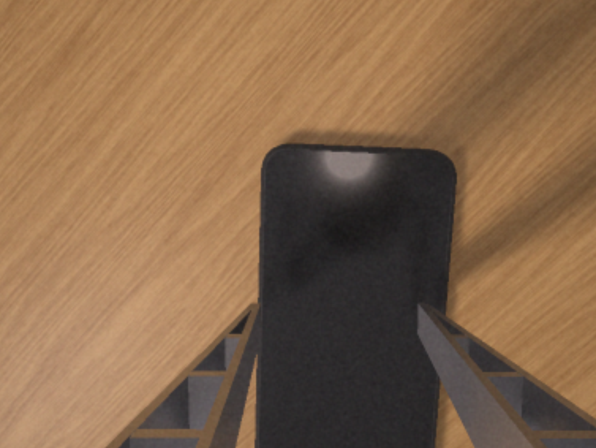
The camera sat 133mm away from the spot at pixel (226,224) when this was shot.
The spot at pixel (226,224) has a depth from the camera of 133mm.
